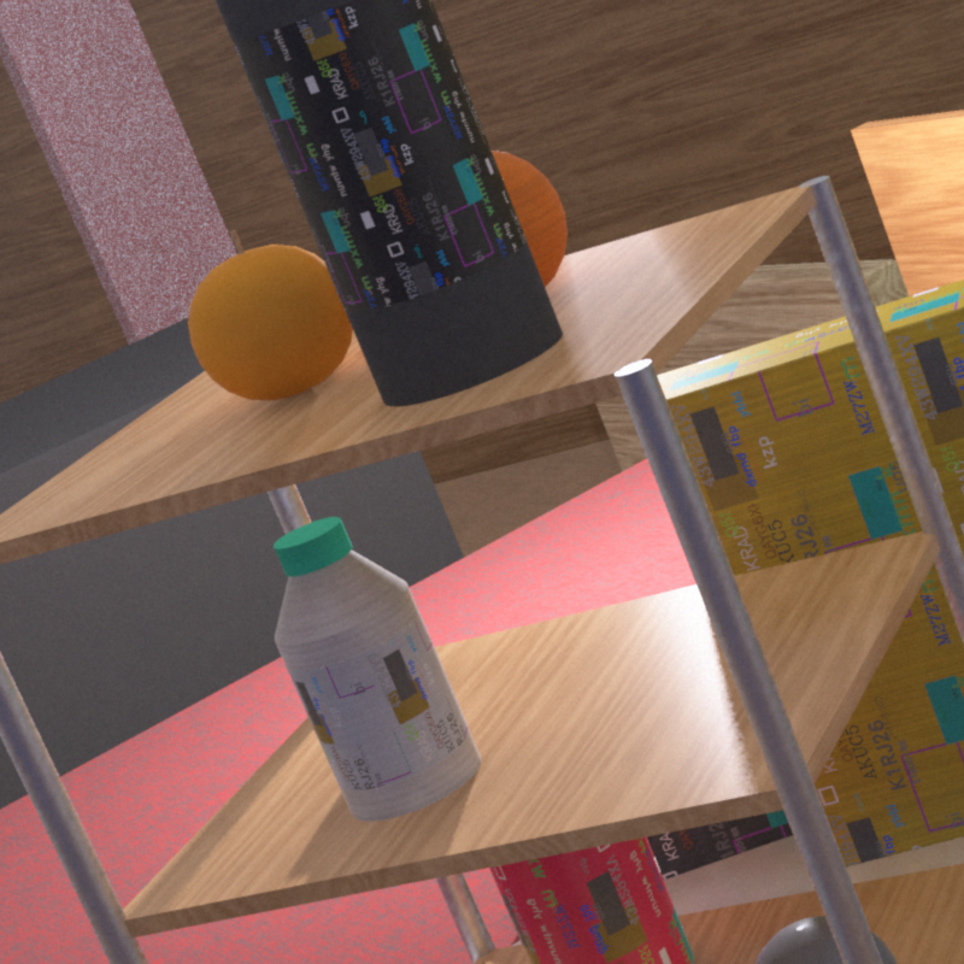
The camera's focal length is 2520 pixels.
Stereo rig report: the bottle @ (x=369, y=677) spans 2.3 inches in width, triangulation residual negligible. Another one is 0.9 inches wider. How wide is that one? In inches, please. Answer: 3.2 inches
